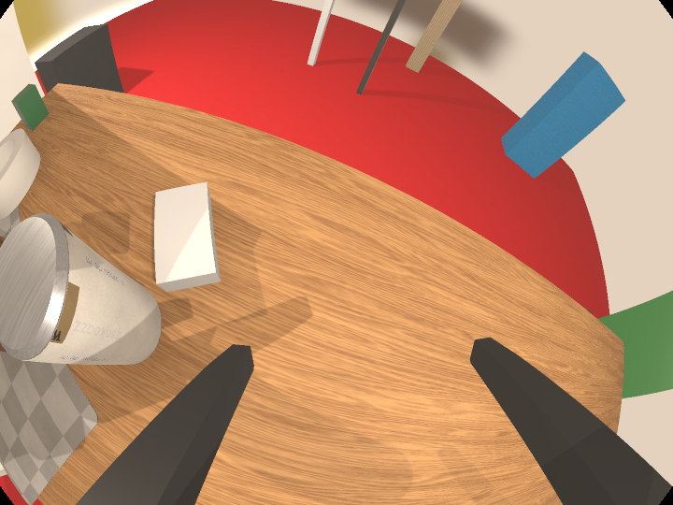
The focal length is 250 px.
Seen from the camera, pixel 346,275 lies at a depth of 221 mm.
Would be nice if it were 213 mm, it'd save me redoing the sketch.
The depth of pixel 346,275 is 221 mm.
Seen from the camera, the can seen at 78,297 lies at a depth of 64 mm.
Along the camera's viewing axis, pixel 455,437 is 186 mm out.
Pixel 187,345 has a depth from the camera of 162 mm.
